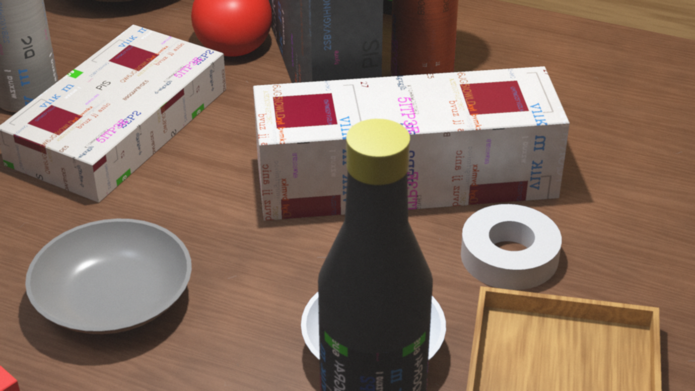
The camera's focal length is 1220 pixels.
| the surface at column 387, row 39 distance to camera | 107 cm |
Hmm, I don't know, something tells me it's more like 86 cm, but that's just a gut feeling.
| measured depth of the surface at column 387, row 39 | 107 cm |
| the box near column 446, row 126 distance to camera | 85 cm |
